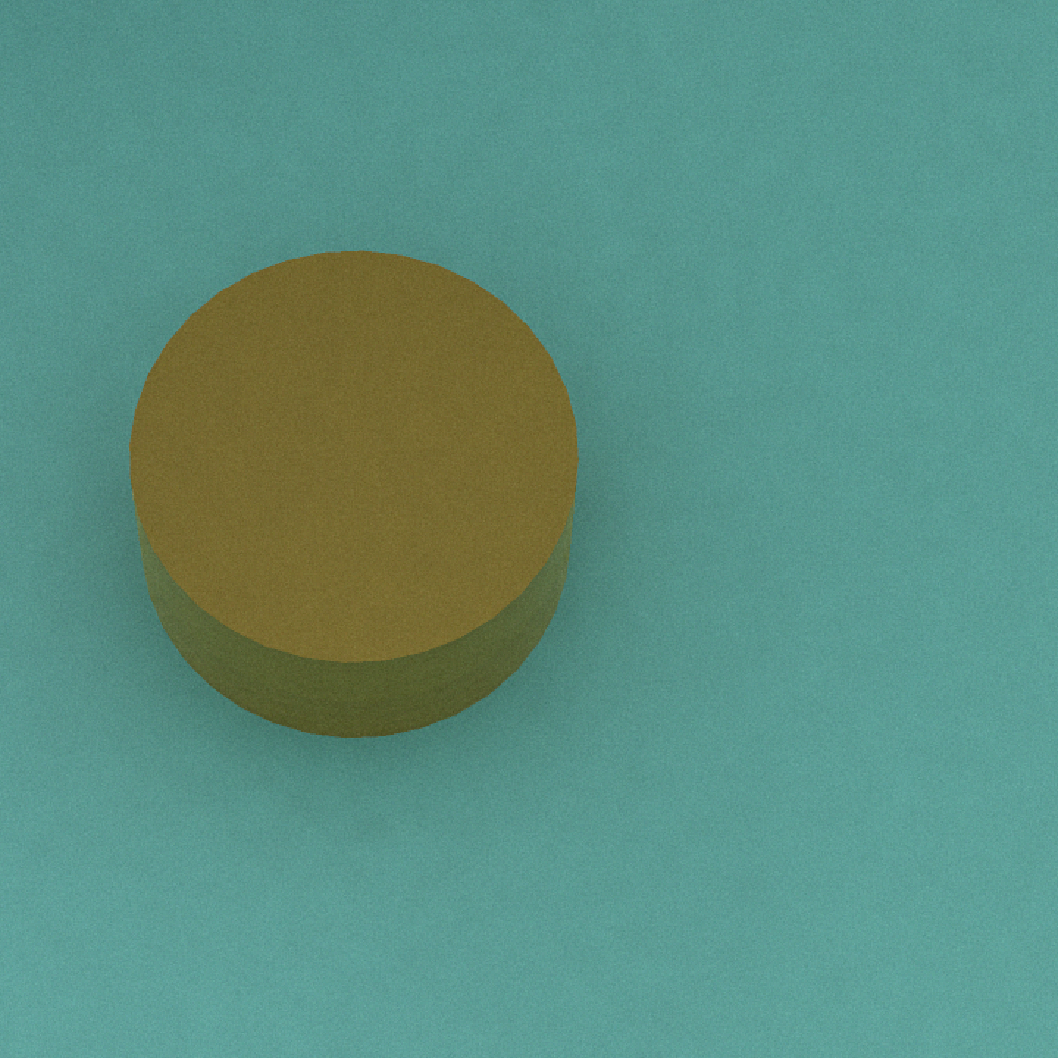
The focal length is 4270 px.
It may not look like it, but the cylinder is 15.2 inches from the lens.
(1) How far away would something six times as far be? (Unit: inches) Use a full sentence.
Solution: Going by the figure you gave, it's 91.2 inches.
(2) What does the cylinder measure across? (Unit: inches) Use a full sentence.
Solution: Measured across, the cylinder comes to 1.6 inches.
